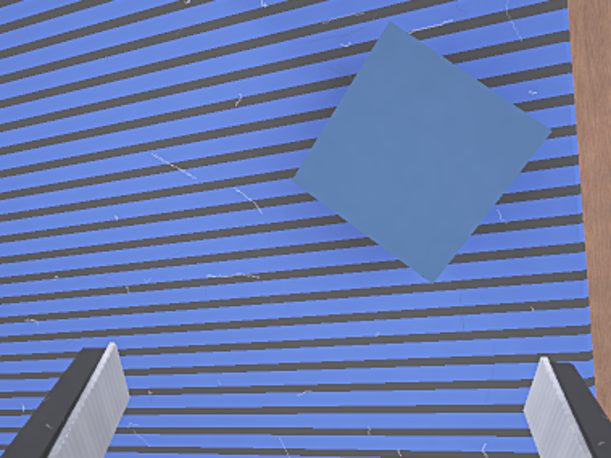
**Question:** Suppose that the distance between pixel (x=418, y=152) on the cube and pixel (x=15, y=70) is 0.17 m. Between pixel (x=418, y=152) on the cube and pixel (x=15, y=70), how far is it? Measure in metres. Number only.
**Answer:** 0.17

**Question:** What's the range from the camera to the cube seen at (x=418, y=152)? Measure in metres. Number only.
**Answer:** 0.125

